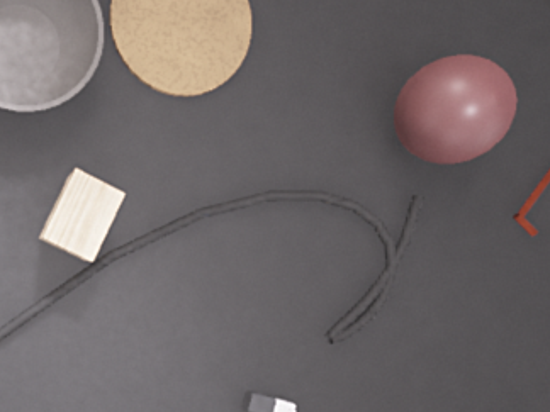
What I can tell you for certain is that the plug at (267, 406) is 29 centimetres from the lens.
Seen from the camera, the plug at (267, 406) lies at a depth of 29 centimetres.
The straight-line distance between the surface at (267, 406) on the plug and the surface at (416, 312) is 10 centimetres.
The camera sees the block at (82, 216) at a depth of 24 centimetres.
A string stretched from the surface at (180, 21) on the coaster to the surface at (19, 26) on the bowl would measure 8 centimetres.
